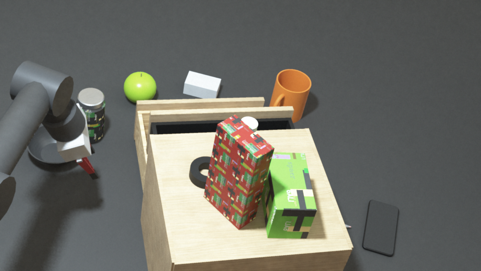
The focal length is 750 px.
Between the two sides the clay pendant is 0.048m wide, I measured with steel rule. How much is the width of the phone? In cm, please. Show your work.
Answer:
Depth ≈ 164.7 cm
Edge pixels: (365, 225), (396, 230)
Size in pixels = √((396 - 365)² + (230 - 225)²) = 31 px
Actual size = depth × size in pixels / focal length = 164.7 × 31 / 750 = 6.8 cm
